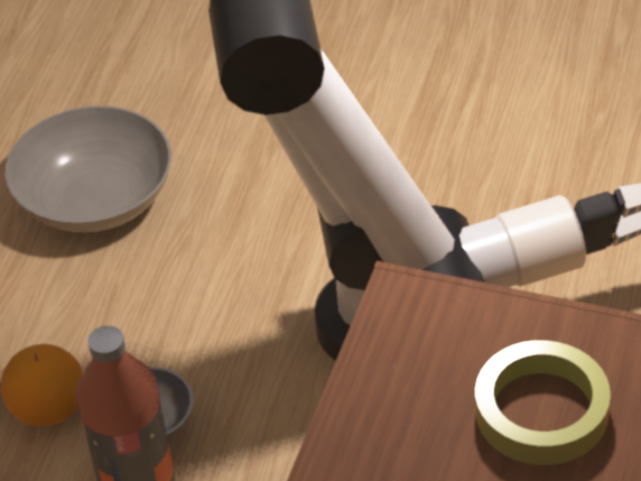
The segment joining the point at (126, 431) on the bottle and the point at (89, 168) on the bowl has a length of 0.49 metres.
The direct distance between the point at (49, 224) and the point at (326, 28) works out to 0.44 metres.
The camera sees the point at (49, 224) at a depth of 1.98 metres.
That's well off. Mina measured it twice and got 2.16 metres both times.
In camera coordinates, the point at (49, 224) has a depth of 2.16 metres.
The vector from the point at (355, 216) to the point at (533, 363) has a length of 0.31 metres.
